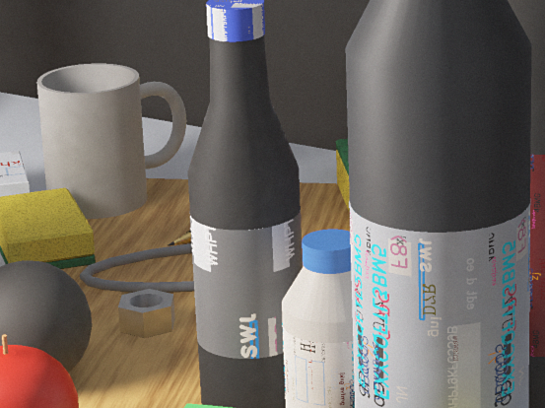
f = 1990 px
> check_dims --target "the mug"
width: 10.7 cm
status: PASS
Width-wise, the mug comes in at 10.7 cm.
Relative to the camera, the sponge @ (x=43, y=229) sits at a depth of 130.9 cm.
